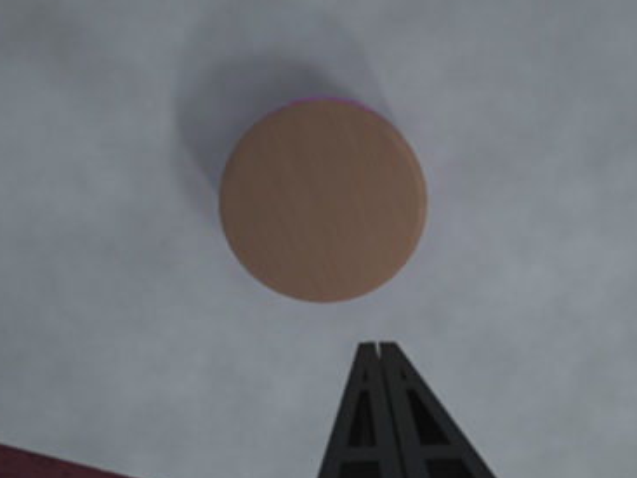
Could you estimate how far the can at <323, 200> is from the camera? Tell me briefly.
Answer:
225 mm or so.
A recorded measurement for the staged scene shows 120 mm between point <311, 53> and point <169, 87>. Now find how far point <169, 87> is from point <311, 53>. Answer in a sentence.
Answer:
I get 120 mm.
